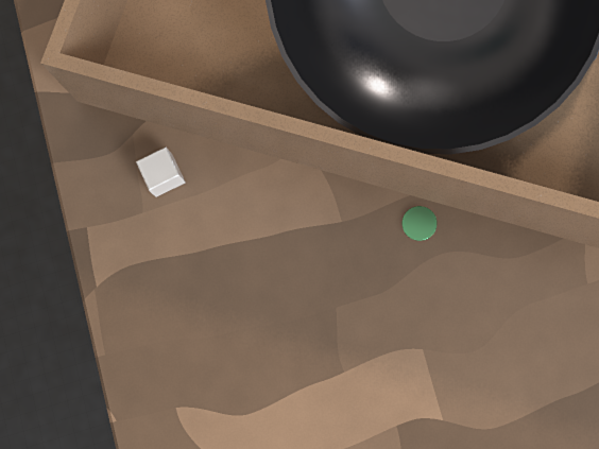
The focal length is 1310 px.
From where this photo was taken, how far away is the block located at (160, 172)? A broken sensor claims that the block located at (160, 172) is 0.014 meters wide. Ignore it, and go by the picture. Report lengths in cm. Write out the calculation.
Actual size: about 2.0 cm
Edge pixels: (145, 179), (176, 164)
Size in pixels = sqrt((176 - 145)^2 + (179 - 164)^2) = 34 px
Distance from the camera = focal length * actual size / size in pixels = 1310 * 2.0 / 34 = 77.1 cm
